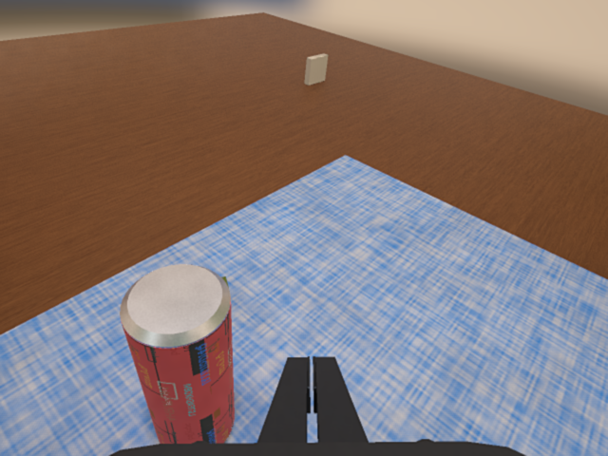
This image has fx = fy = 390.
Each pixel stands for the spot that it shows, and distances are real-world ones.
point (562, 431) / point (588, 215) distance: 95.4 inches
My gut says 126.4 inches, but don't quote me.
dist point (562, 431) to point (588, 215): 95.4 inches
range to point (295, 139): 103.6 inches
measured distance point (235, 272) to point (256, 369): 4.3 inches
